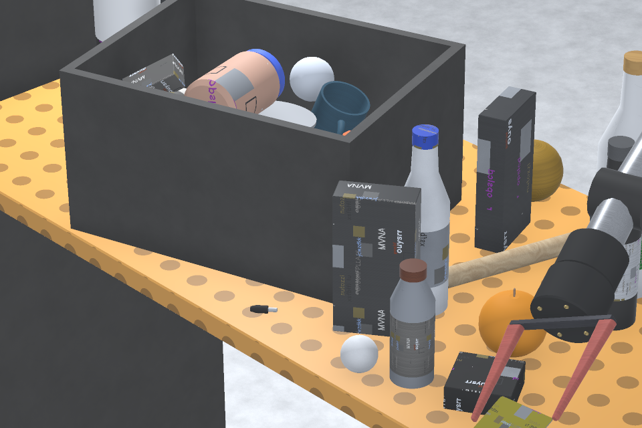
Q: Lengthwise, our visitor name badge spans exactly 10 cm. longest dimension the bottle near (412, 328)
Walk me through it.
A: Depth ≈ 241.5 cm
Opposite edges: (411, 388), (413, 258)
Size in the image = √((413 − 411)² + (388 − 258)²) = 130 px
Focal length ≈ 2190 px
Real size = depth × size in the image ÷ focal length = 241.5 × 130 ÷ 2190 = 14.3 cm
